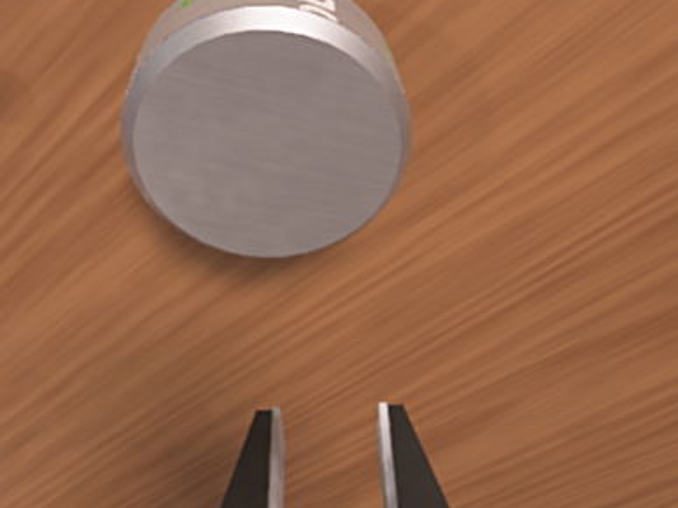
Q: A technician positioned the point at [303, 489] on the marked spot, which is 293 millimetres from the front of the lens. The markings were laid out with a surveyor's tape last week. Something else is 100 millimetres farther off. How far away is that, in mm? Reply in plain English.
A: That would be 393 millimetres.
